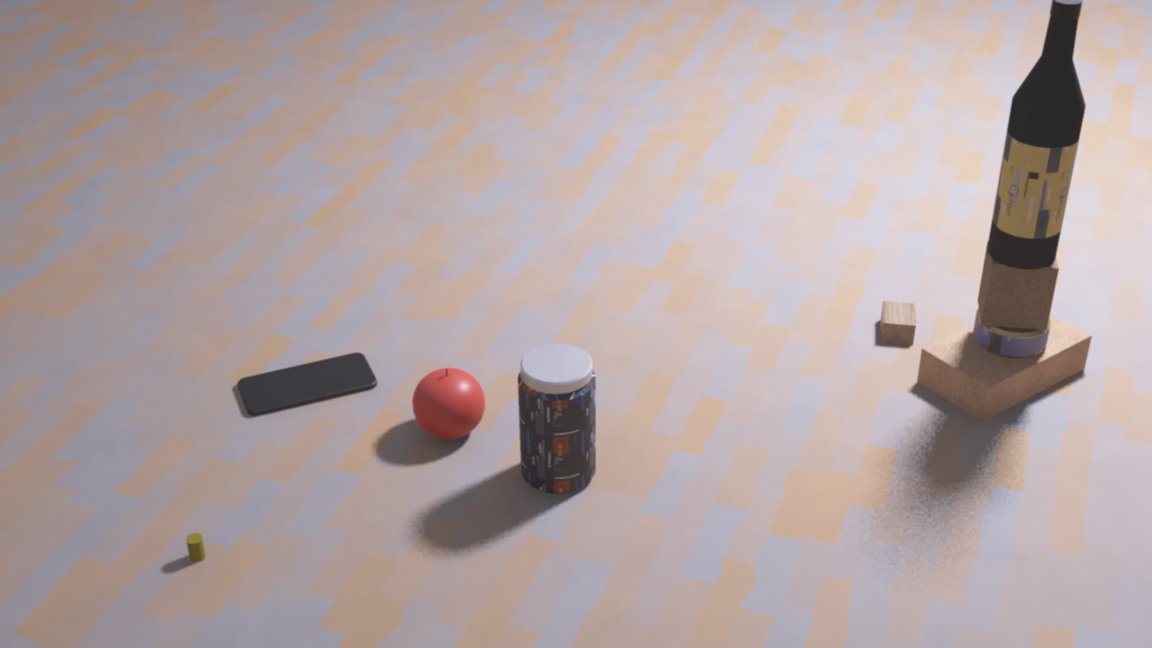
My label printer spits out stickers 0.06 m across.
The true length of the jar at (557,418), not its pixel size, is 0.16 m.
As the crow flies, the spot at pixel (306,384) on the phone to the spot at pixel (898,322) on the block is 0.72 m.
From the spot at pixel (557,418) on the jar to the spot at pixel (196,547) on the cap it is 0.39 m.
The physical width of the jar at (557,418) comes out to 0.08 m.
